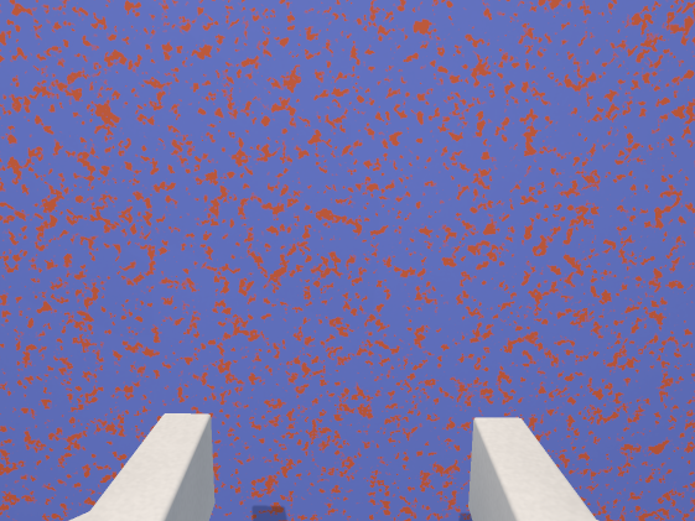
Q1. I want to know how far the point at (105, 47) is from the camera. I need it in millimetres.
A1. 121

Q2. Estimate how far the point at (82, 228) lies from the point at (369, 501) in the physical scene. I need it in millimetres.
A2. 95

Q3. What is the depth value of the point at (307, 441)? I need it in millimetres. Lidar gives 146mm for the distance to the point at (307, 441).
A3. 146

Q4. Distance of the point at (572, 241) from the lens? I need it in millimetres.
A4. 138

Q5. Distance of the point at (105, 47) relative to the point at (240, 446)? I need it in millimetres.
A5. 95

